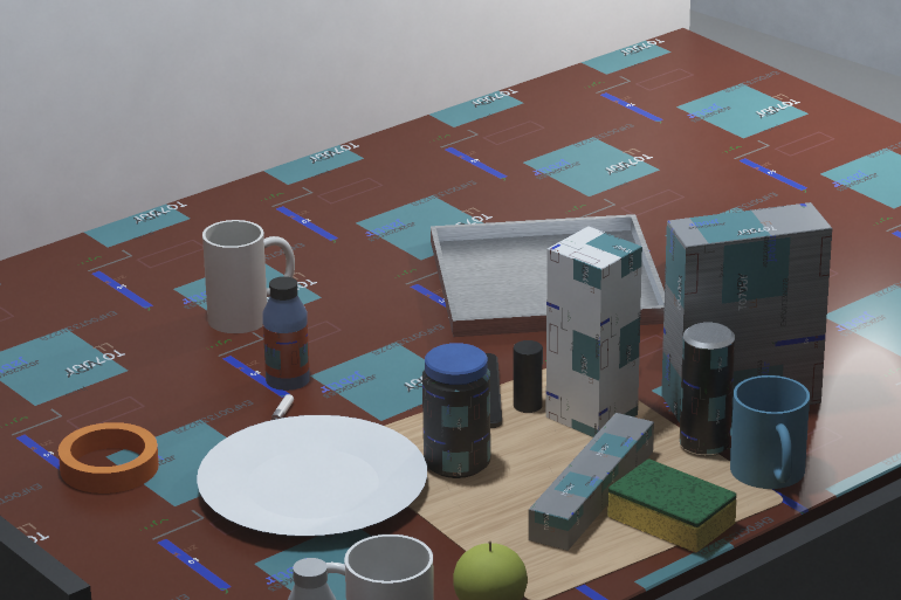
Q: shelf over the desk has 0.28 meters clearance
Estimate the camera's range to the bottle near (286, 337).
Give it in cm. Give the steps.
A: Real size ≈ 12.5 cm
Edges: (282, 276), (288, 389)
Size in pixels = sqrt((288 - 282)^2 + (389 - 276)^2) = 113 px
Focal length ≈ 2840 px
Depth = focal length * real size / size in pixels = 2840 * 12.5 / 113 = 314.2 cm
